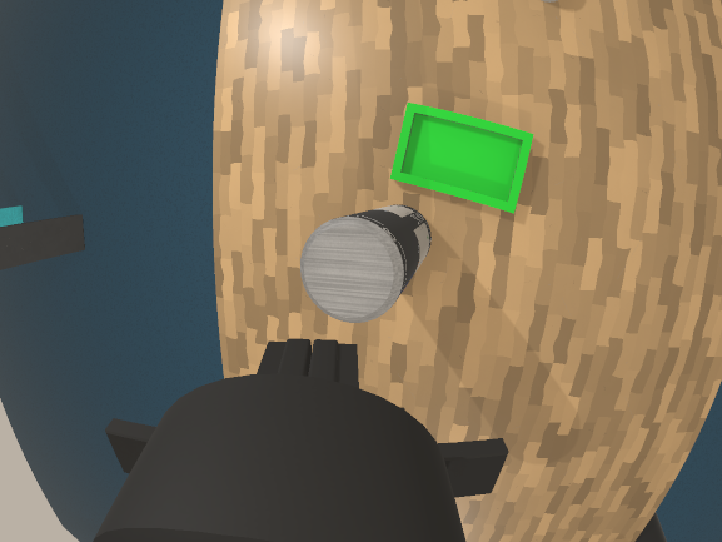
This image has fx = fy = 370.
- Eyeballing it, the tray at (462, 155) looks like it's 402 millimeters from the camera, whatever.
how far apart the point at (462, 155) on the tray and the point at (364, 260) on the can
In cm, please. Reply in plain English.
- In the real scene, the point at (462, 155) on the tray and the point at (364, 260) on the can are separated by 15 centimetres, point to point.
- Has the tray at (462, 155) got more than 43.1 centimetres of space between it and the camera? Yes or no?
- no
